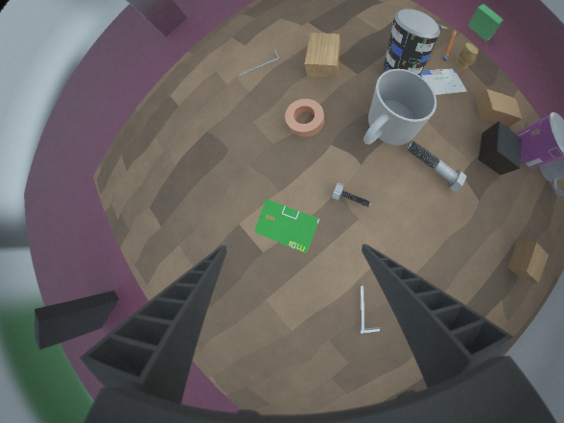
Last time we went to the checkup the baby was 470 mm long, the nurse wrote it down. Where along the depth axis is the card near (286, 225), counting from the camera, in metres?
around 0.321 m
